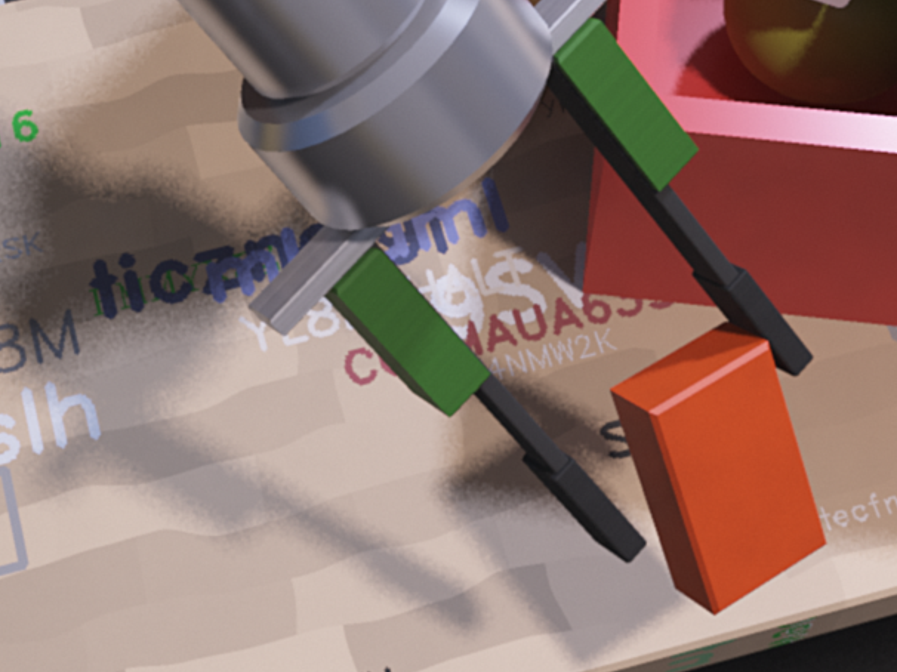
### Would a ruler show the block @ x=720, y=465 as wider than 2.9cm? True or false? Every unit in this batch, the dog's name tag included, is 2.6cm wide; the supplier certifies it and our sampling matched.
true

